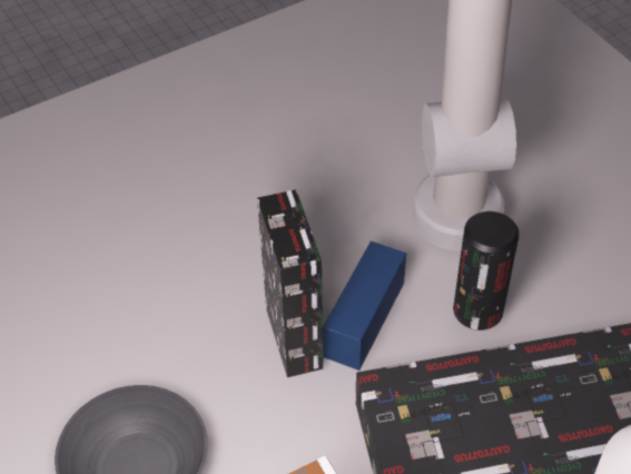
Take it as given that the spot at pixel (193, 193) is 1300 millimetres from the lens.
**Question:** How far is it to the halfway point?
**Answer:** 650 millimetres.

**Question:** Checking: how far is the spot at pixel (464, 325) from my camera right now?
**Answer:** 1165 millimetres.

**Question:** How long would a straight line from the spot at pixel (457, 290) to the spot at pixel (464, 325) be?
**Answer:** 46 millimetres.

